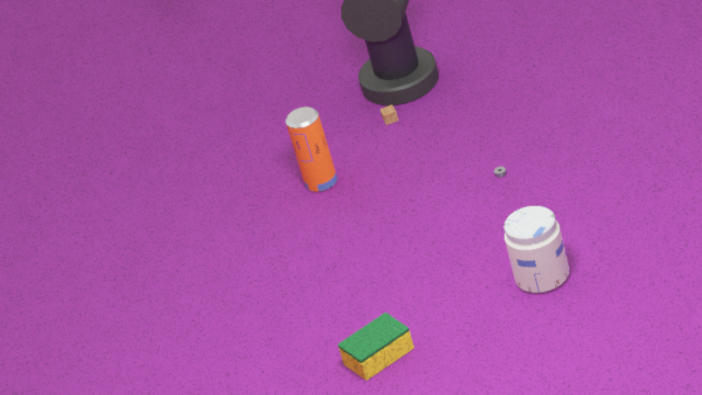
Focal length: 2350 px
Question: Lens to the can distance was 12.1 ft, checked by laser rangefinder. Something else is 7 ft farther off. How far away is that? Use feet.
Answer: 19.1 ft

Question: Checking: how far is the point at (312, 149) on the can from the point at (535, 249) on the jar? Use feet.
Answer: ~1.6 ft

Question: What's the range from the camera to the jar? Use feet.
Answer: ~11 ft

